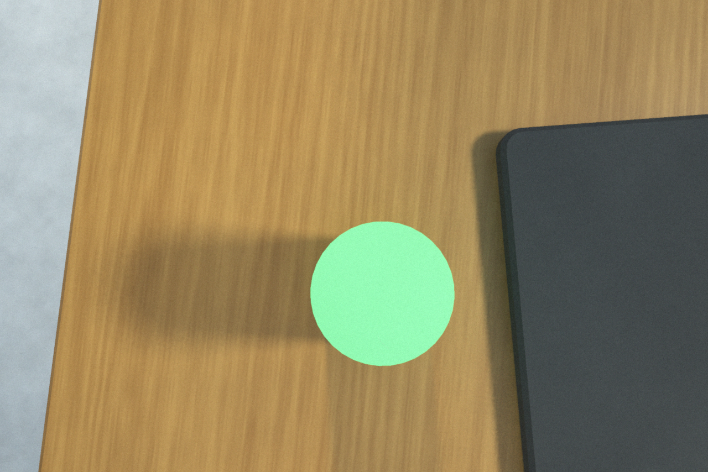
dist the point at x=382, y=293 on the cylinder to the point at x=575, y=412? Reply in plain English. roughly 10.7cm
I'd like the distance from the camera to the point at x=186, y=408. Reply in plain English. Maybe 25.7cm.
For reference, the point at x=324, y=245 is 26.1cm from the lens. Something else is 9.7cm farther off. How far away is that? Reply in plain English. Going by the figure you gave, it's 35.8cm.
